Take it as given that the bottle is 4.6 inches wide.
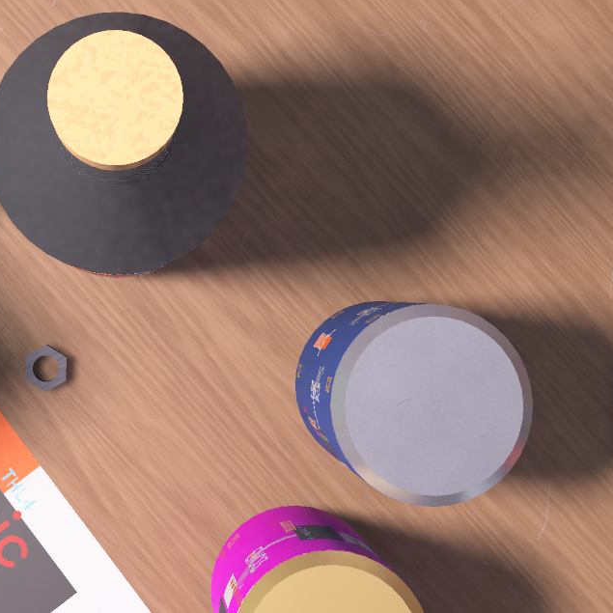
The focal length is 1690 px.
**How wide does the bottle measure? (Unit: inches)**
4.6 inches

